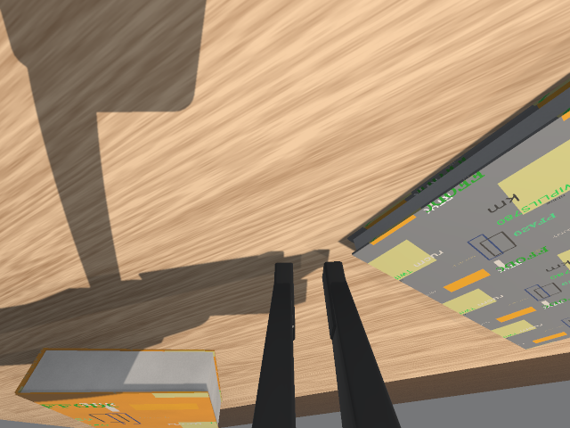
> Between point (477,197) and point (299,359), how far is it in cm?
20.4 centimetres
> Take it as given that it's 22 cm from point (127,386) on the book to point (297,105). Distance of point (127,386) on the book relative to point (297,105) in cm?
22 centimetres
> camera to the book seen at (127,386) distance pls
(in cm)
17.9 centimetres
